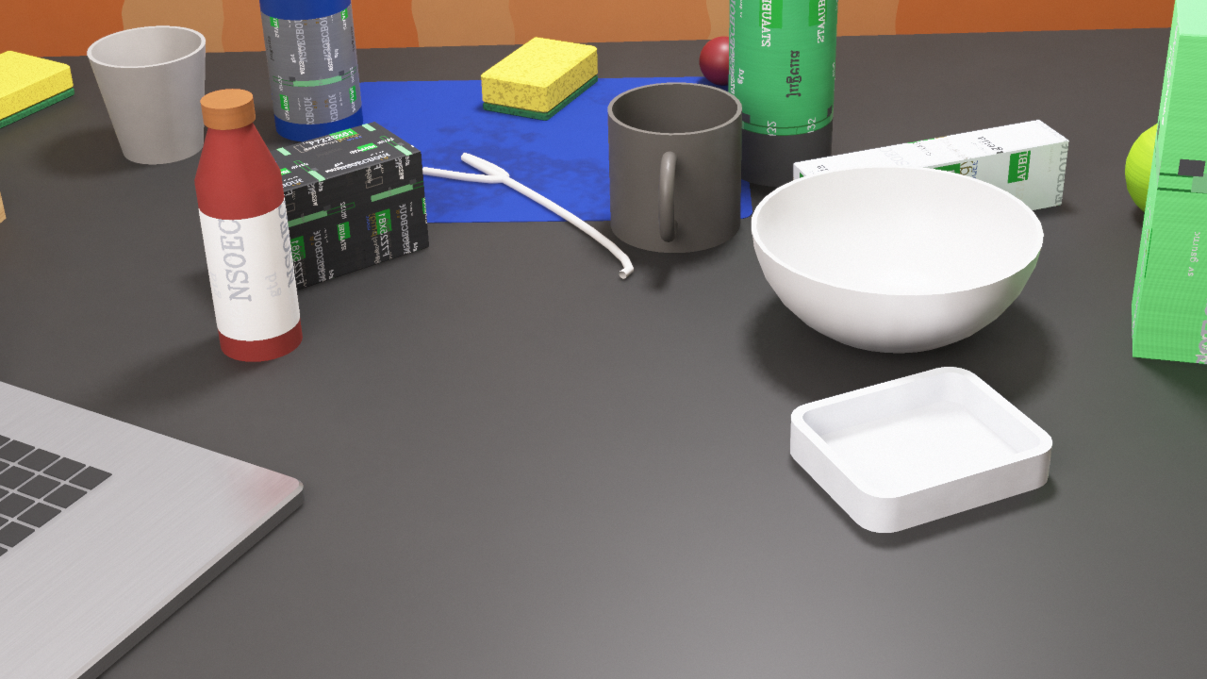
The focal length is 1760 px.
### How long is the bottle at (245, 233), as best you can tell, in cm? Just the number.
16.7

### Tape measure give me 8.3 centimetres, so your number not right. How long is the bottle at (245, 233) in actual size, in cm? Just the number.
8.3

